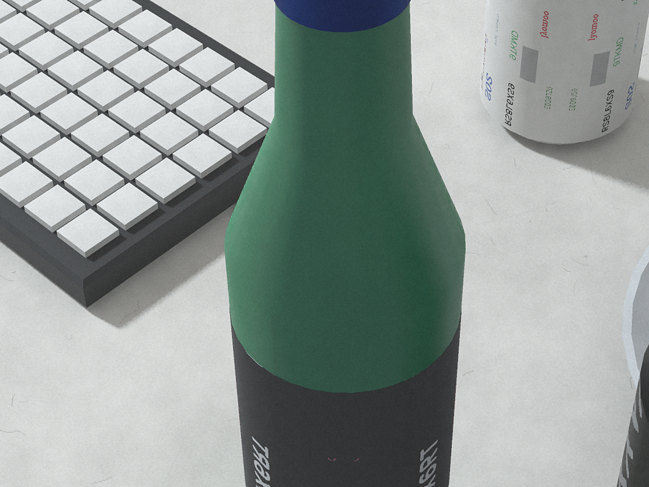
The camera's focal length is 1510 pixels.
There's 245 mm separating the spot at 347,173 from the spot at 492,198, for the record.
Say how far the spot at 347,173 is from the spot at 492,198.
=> 245 mm
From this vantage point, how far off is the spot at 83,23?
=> about 616 mm
